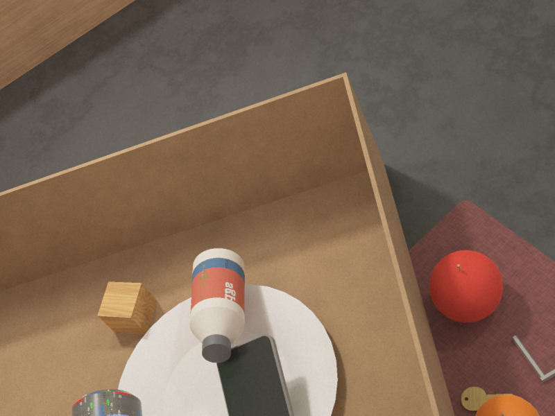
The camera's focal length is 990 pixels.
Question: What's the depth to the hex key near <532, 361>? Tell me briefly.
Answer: Close to 38.4in.

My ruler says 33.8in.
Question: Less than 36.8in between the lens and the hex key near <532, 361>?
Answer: yes

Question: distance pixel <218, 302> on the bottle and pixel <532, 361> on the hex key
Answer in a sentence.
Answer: It comes to 11.2in.

